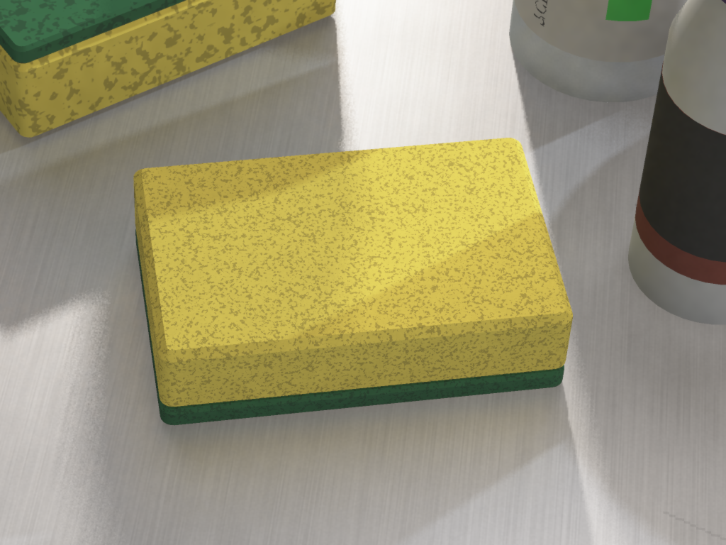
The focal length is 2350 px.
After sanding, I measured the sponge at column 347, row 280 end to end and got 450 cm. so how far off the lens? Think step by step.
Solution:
450 cm can't be right, so I'll go by the picture.
Physical size: about 10.1 cm
Opposite edges: (144, 298), (555, 257)
Size in pixels = sqrt((555 - 144)^2 + (298 - 257)^2) = 413 px
Depth = focal length * physical size / size in pixels = 2350 * 10.1 / 413 = 57.5 cm
